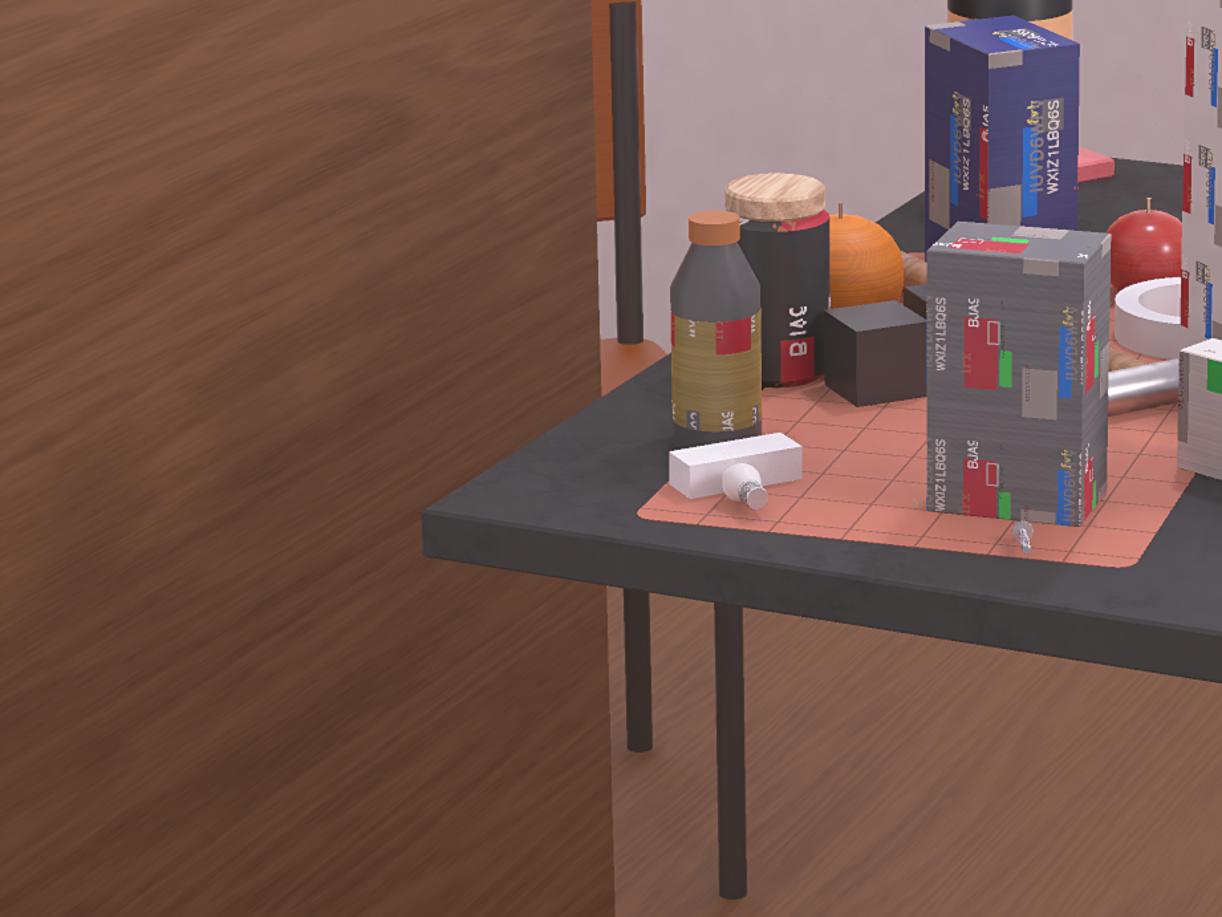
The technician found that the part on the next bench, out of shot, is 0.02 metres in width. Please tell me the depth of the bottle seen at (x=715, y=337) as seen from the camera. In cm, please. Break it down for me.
Real span ~ 5.2 cm
Opposite edges: (672, 330), (760, 329)
Span in the image = sqrt((760 - 672)**2 + (330 - 329)**2) = 88 px
Focal length ~ 3960 px
Distance from the camera = focal length * real span / span in the image = 3960 * 5.2 / 88 = 234.0 cm
